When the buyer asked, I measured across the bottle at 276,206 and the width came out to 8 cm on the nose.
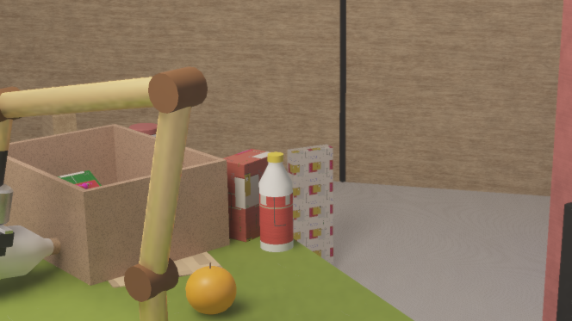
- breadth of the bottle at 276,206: 8 cm.
